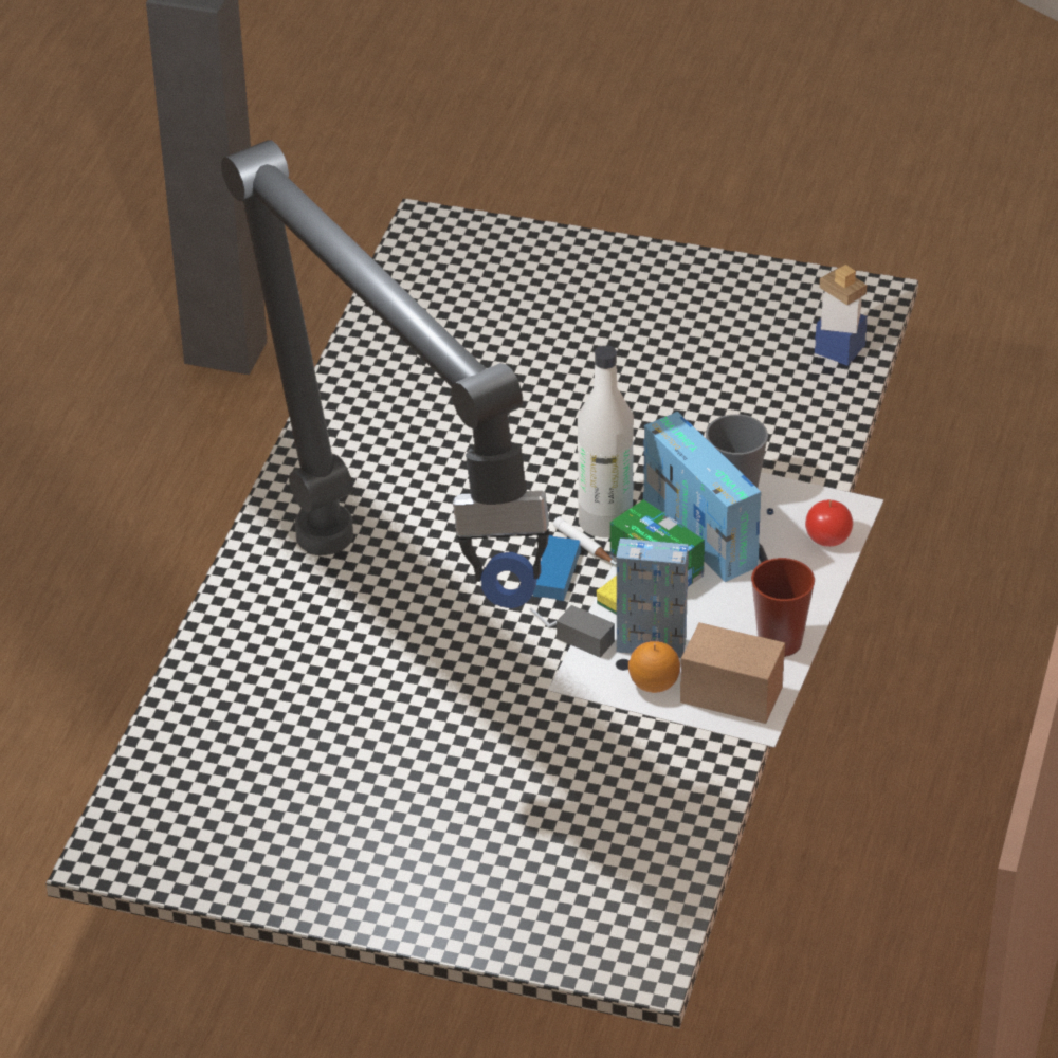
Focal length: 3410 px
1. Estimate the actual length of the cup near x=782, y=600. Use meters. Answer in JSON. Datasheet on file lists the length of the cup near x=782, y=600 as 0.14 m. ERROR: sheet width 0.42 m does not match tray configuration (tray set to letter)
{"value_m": 0.14}
